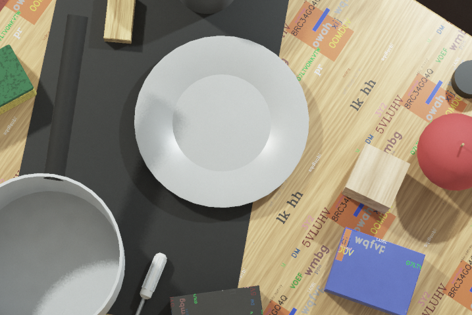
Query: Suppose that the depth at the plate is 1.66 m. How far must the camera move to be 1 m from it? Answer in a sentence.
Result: That would be 0.66 m.
